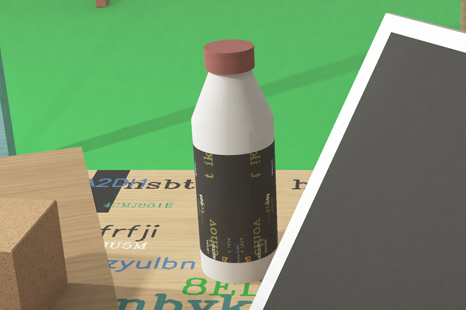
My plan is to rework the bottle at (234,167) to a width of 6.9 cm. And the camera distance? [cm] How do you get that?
Physical size ≈ 5.0 cm
Edge pixels: (194, 163), (275, 159)
Size in the image = √((275 - 194)² + (163 - 159)²) = 81 px
Focal length ≈ 910 px
Distance = focal length · physical size / size in the image = 910 · 5.0 / 81 = 56.2 cm
